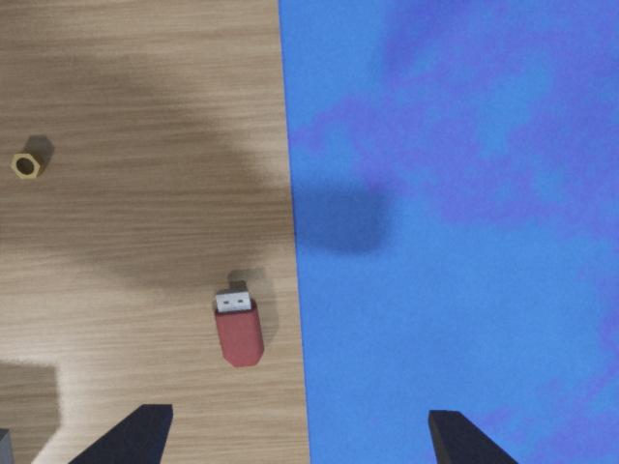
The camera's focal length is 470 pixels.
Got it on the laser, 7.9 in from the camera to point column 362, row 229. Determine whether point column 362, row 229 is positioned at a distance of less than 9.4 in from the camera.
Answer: Yes.
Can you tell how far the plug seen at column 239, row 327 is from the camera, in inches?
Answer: 8.1 in.
